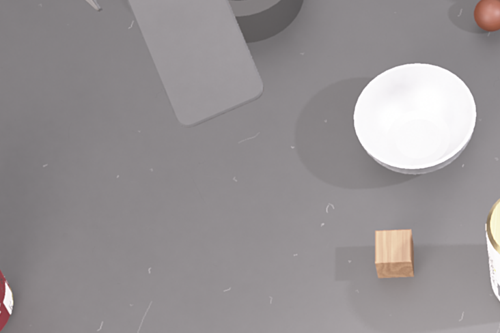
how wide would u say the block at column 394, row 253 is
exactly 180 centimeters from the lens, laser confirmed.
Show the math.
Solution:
Distance from the camera ~ 180.0 cm (as stated)
Opposite edges: (375, 254), (413, 252)
Apparent size = sqrt((413 - 375)**2 + (254 - 252)**2) = 38 px
Focal length ~ 1990 px
Physical size = distance from the camera * apparent size / focal length = 180.0 * 38 / 1990 = 3.4 cm
